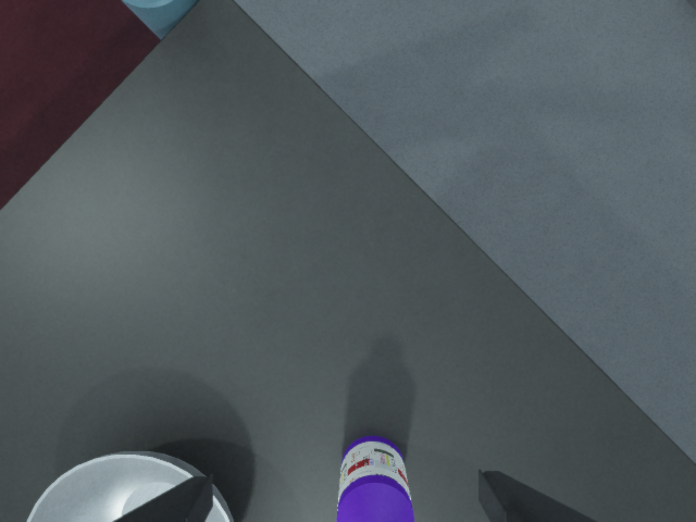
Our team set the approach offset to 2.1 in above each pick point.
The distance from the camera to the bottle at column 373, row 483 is 16.5 in.
